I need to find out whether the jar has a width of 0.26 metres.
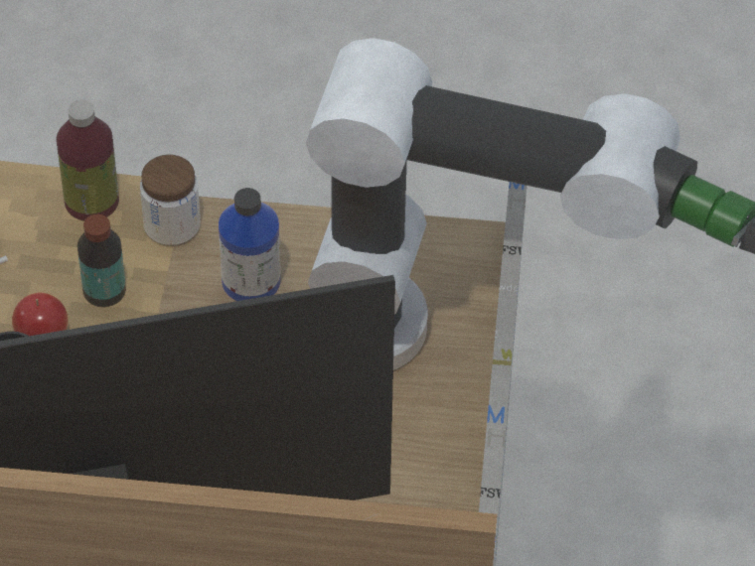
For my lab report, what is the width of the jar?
0.07 metres
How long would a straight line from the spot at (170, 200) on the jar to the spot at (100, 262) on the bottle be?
0.12 metres
